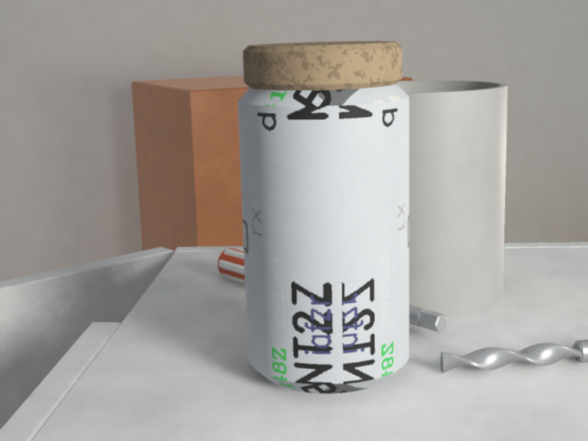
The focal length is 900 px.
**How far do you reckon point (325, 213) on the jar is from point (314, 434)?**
7.5 centimetres

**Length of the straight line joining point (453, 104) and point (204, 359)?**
15.3 centimetres

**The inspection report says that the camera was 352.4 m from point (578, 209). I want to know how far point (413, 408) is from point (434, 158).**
12.5 centimetres

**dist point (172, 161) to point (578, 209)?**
189.7 centimetres

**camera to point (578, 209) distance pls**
352.4 m can't be right. It looks like about 352.4 centimetres.

